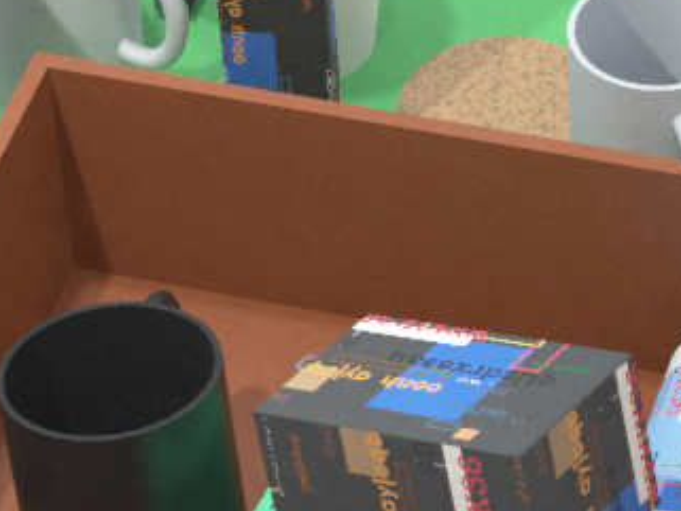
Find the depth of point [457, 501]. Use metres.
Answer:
~1.67 metres
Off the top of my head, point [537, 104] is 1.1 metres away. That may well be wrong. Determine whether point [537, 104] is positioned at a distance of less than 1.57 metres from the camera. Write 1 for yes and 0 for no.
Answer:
0
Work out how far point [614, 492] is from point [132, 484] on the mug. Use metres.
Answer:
~0.2 metres
